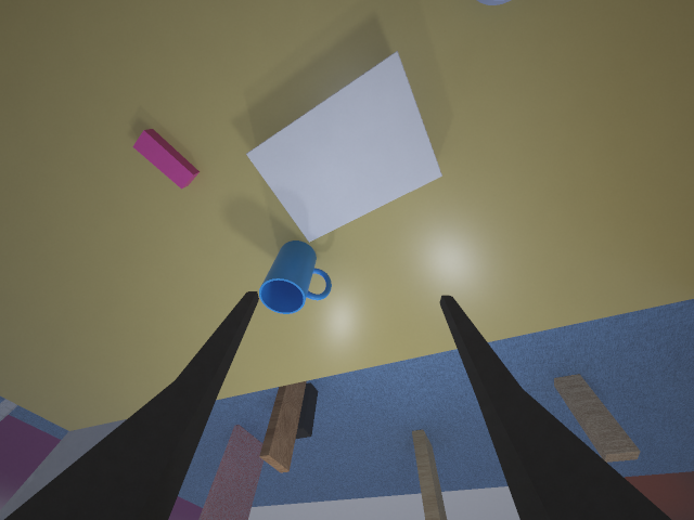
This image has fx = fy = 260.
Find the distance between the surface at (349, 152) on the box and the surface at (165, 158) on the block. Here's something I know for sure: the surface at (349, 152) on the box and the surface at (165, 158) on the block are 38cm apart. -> 38cm.
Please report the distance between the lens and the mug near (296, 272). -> About 54cm.
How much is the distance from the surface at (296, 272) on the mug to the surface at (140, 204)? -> About 42.1cm.
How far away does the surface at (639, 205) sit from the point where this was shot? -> About 55.6cm.
